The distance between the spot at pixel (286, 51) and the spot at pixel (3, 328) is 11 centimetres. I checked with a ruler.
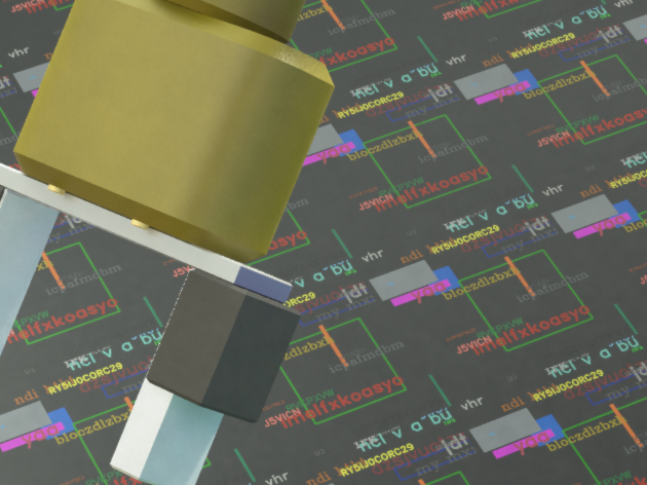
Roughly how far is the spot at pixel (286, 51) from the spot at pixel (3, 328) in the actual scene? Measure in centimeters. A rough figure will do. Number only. 11
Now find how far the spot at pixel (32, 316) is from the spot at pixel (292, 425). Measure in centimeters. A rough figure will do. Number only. 19
